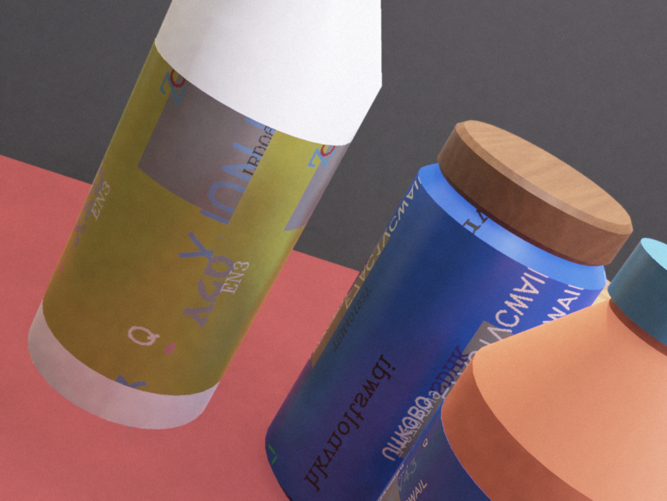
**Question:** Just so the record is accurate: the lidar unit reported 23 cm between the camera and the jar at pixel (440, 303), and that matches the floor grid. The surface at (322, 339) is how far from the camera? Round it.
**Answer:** It's 26 cm away.

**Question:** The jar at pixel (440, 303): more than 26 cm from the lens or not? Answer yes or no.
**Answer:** no

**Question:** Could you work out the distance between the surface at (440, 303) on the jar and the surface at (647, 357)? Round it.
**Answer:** Straight line: 7 cm.

